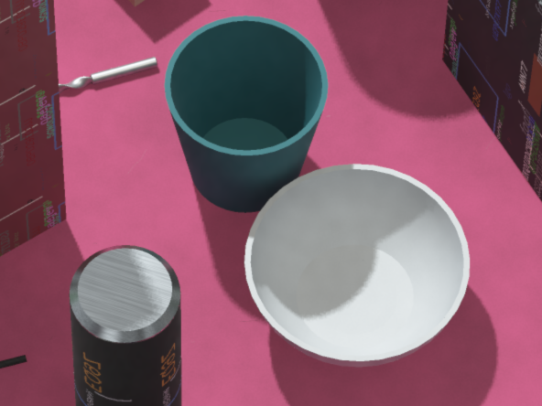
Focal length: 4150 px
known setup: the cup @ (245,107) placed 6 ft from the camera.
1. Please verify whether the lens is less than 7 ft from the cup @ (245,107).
Yes
